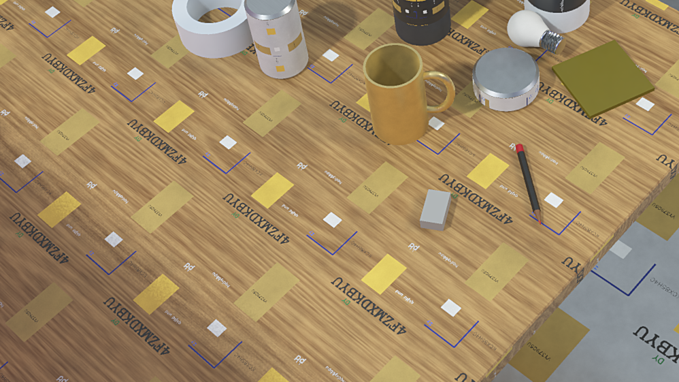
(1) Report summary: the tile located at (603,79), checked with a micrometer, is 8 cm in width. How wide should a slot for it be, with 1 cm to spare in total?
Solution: That comes to 9 cm.
